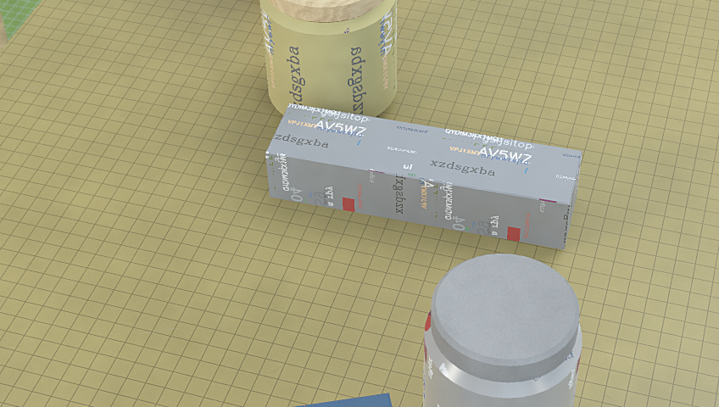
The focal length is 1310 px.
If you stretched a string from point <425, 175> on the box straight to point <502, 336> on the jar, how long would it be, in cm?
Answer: 23 cm.
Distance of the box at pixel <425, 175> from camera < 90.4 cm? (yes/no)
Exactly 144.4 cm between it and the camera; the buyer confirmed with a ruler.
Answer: No.
